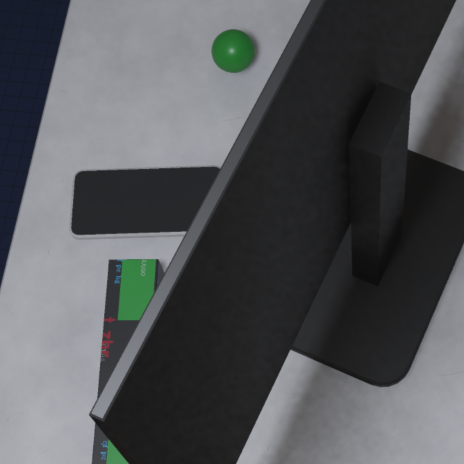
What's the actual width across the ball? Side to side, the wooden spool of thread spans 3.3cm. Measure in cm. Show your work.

Distance from the camera: about 119.9 cm
Edges: (211, 51), (255, 51)
Apparent size = 255 - 211 = 44 px
Focal length: about 1240 px
Physical size = distance from the camera * apparent size / focal length = 119.9 * 44 / 1240 = 4.3 cm
